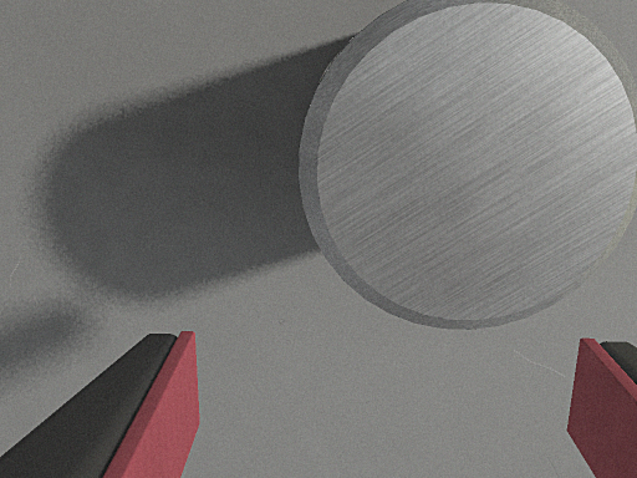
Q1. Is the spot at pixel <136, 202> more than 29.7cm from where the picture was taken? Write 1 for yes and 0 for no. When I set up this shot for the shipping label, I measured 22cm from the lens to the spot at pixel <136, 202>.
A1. 0

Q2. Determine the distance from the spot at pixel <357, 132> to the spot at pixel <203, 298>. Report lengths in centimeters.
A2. 13.2cm

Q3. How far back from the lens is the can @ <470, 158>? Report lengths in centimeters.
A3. 11.5cm

